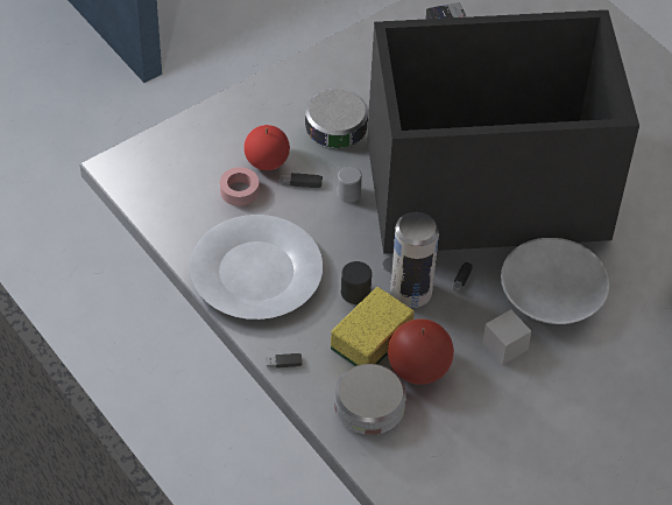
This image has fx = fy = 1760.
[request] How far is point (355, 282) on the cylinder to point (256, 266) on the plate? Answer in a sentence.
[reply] They're about 0.14 m apart.
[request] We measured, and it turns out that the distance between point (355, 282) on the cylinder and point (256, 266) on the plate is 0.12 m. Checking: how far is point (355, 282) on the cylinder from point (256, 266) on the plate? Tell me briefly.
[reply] According to the information above, 0.12 m.
